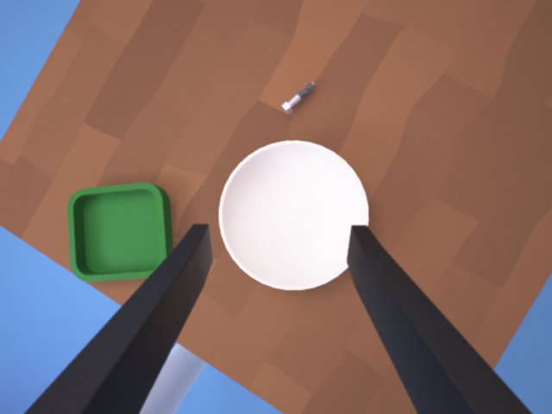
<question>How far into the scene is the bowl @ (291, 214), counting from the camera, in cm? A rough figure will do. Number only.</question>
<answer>33</answer>
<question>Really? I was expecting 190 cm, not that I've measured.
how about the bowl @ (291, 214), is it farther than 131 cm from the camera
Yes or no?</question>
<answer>No</answer>
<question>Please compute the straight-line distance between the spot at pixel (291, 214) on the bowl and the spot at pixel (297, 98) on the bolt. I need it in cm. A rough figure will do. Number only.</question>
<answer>13</answer>
